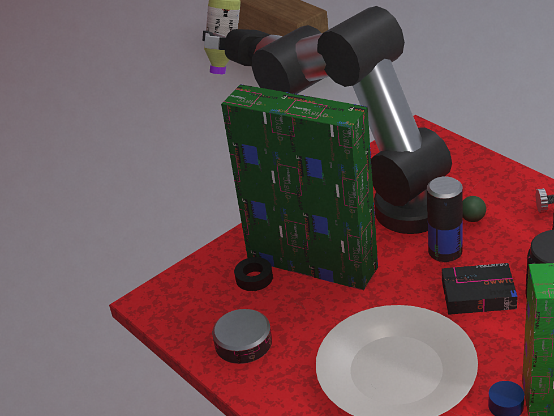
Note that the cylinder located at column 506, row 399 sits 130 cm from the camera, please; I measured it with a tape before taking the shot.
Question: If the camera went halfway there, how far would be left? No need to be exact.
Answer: 65 cm.

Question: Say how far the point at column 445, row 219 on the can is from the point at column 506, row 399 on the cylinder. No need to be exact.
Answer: 31 cm.

